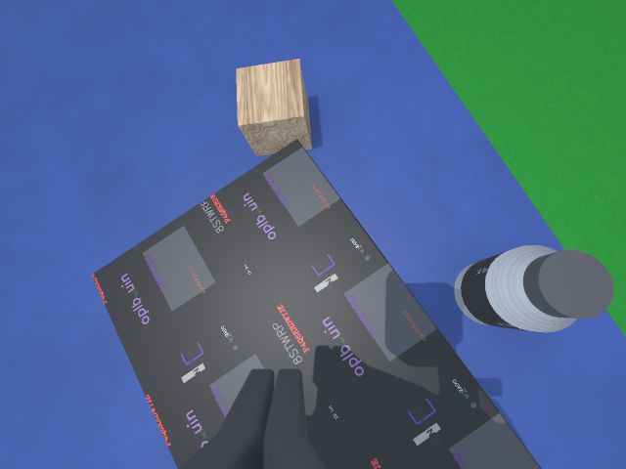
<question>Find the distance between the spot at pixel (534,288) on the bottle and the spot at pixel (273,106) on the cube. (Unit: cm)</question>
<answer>Approx. 19.4 cm.</answer>
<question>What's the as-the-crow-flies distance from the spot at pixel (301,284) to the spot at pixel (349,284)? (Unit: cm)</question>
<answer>Approx. 2.2 cm.</answer>
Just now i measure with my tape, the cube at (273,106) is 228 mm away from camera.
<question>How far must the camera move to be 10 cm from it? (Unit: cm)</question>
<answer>12.8 cm.</answer>
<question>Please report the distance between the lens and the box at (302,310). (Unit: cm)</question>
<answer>Approx. 14.6 cm.</answer>
